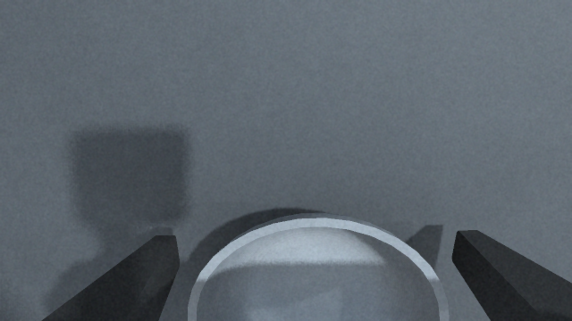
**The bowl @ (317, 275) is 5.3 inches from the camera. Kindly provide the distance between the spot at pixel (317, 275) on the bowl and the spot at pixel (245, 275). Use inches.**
1.1

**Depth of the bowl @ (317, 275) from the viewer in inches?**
5.3

